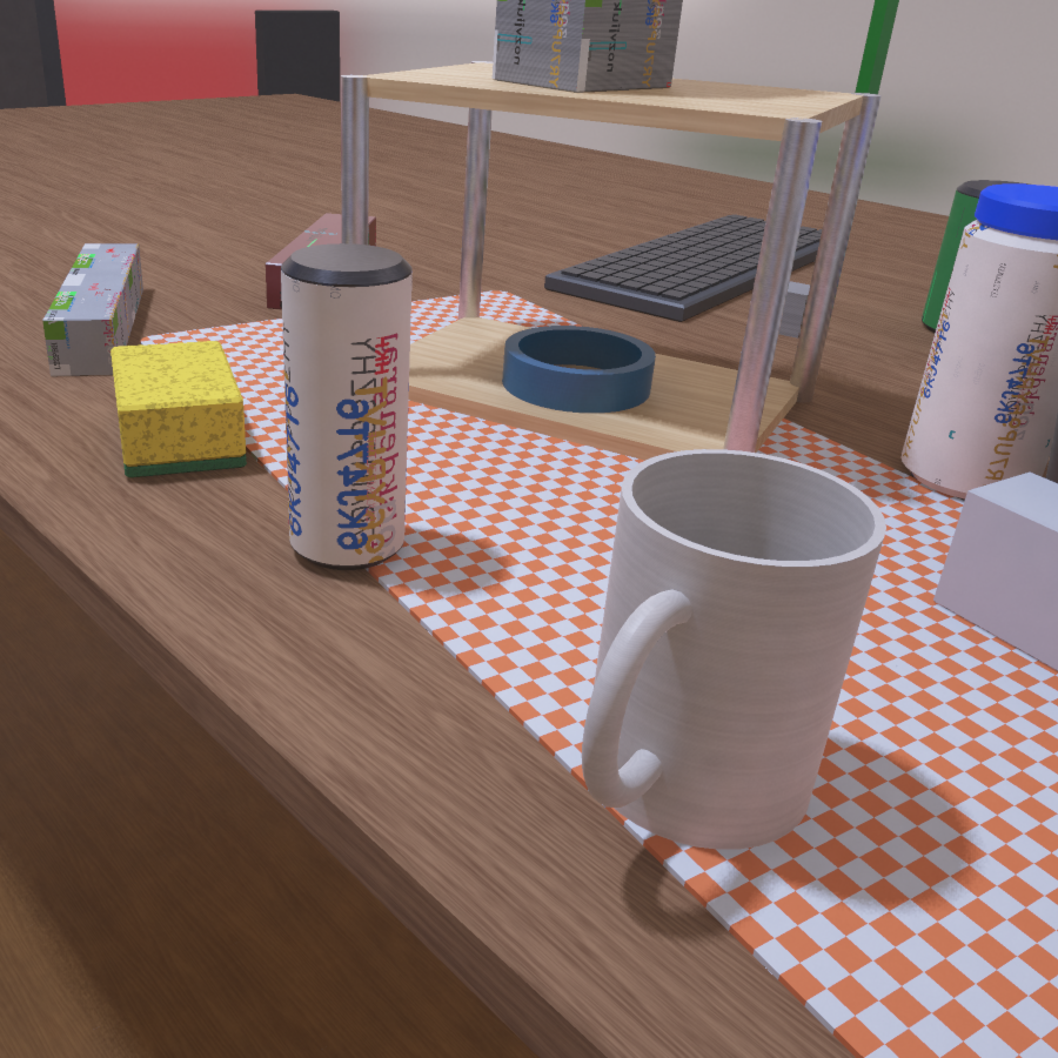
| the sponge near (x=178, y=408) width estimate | 0.062 m |
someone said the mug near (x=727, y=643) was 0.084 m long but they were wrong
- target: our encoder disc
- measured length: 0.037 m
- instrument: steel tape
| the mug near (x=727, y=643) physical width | 0.071 m |
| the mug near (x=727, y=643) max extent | 0.126 m |
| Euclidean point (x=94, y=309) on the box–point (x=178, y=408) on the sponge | 0.186 m |
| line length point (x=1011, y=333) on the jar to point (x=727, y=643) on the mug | 0.319 m |
